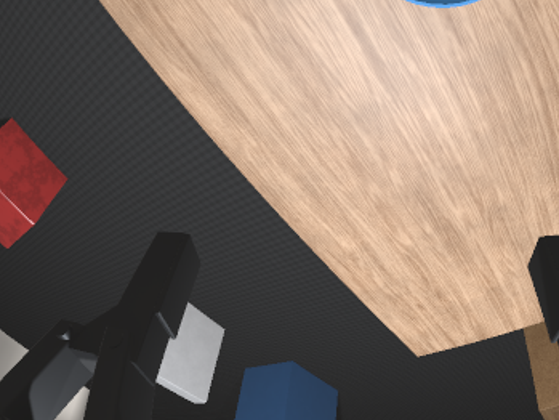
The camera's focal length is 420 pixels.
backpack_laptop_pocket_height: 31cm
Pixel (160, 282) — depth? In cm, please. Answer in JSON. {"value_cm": 9.8}
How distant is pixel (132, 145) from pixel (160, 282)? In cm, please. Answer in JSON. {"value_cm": 146.4}
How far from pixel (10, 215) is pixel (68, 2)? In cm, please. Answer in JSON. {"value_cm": 85.6}
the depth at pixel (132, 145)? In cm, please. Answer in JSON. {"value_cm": 144.7}
